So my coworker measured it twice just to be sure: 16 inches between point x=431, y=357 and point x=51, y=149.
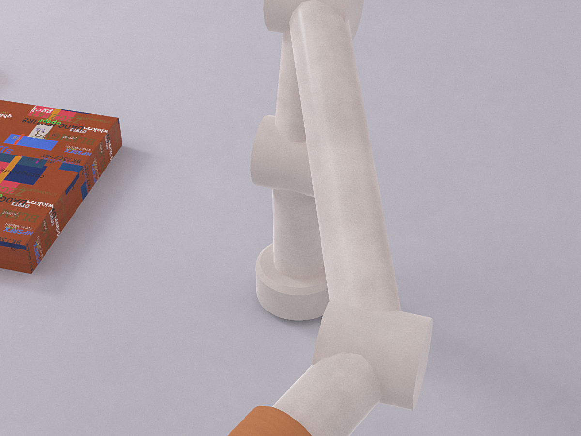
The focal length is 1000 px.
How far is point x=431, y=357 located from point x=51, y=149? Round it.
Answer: 16 inches
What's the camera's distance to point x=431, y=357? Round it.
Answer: 30 inches
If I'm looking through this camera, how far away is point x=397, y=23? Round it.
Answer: 47 inches
